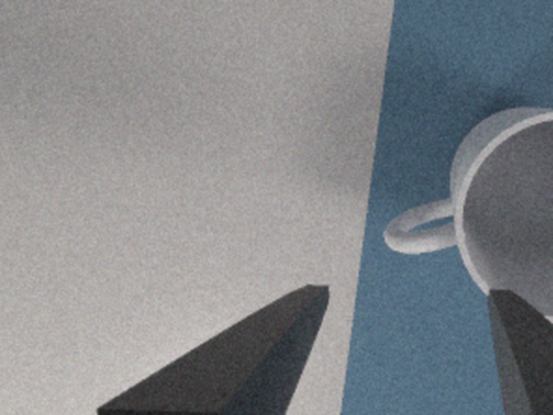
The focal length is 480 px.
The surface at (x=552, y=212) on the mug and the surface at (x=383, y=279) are 11.3 cm apart.
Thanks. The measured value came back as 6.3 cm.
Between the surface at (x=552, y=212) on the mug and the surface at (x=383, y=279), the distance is 6.3 cm.
